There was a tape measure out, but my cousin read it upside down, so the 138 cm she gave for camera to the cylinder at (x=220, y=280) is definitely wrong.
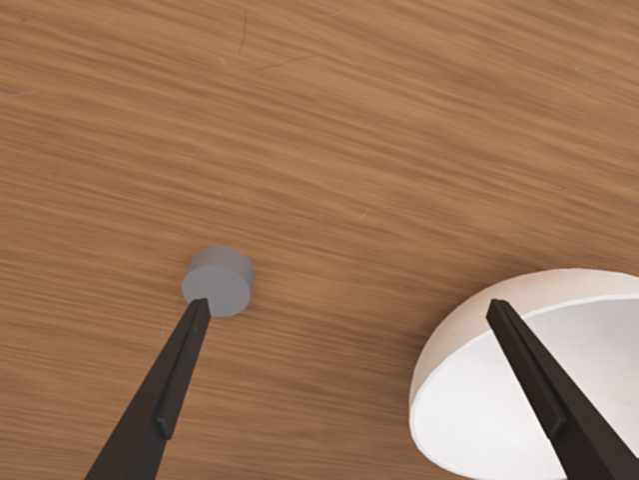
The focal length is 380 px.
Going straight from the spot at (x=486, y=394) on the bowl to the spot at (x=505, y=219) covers 16 cm.
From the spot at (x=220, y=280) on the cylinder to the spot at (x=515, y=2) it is 22 cm.
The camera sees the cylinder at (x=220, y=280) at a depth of 24 cm.
